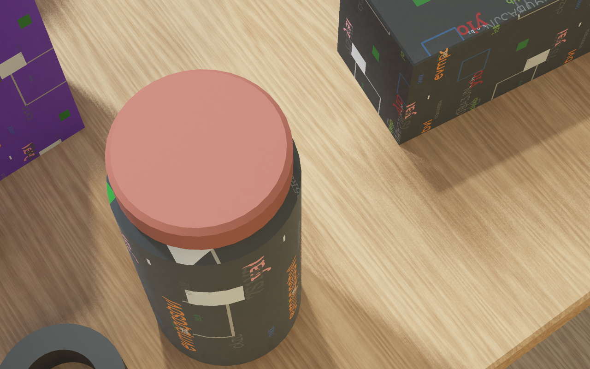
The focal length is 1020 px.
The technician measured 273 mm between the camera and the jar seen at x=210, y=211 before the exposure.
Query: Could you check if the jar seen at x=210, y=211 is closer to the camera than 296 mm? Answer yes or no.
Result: yes
